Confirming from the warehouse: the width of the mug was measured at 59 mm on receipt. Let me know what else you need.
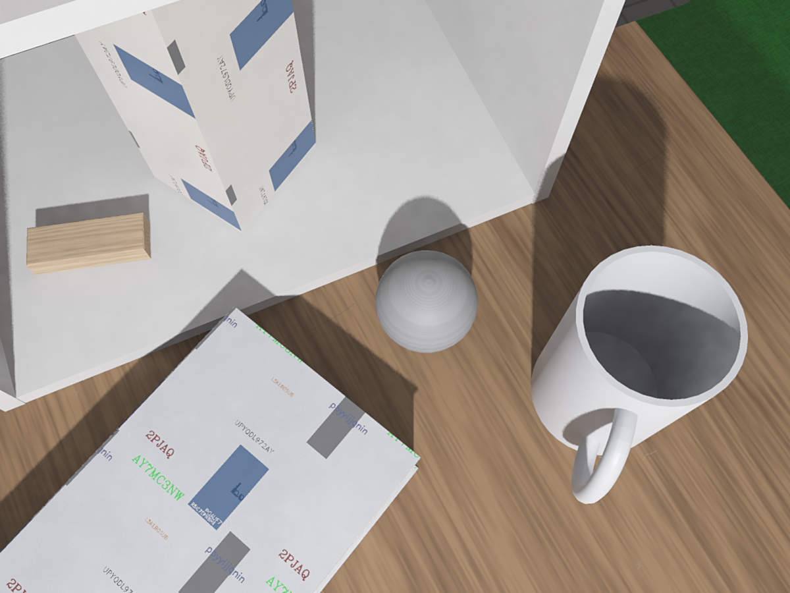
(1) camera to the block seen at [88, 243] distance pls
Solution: Roughly 383 mm
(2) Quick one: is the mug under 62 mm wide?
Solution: Yes
